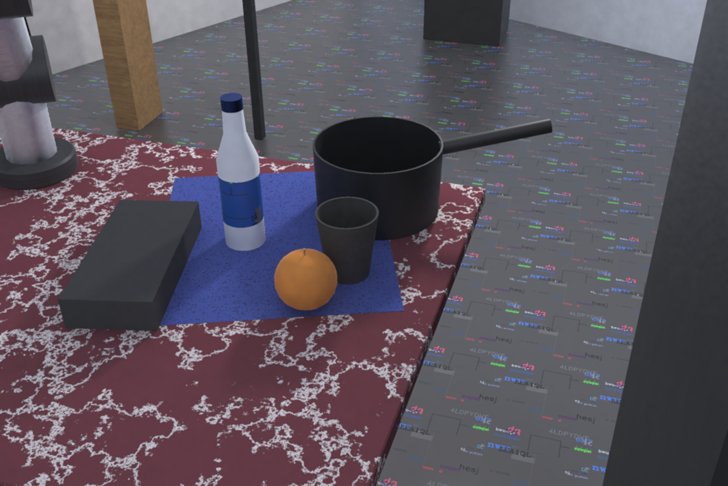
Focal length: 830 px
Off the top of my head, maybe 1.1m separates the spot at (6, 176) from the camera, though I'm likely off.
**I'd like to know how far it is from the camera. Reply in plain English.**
The spot at (6, 176) sits 1.376m from the camera.

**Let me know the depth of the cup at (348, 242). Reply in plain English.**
The camera is separated from the cup at (348, 242) by 1.103m.

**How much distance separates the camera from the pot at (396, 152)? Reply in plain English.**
Seen from the camera, the pot at (396, 152) lies at a depth of 1.375m.

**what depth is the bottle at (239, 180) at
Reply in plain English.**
The scene depth at the bottle at (239, 180) is 1.164m.

